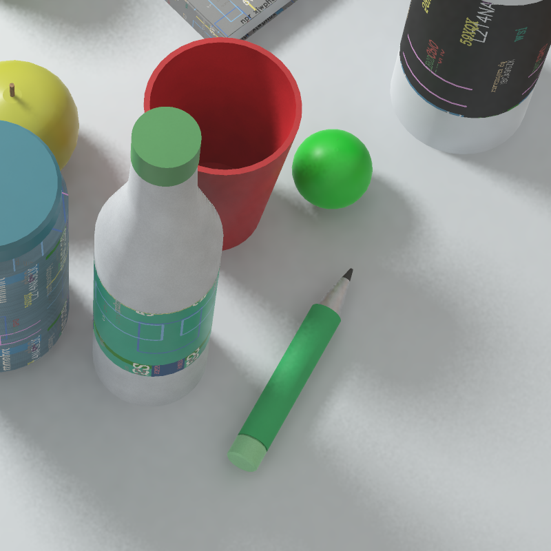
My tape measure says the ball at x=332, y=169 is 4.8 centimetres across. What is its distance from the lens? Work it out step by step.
Real size: about 4.8 cm (your figure)
Opposite edges: (292, 169), (372, 169)
Size in the image = 372 - 292 = 80 px
Focal length: about 2220 px
Distance from the camera = focal length * real size / size in the image = 2220 * 4.8 / 80 = 133.2 cm
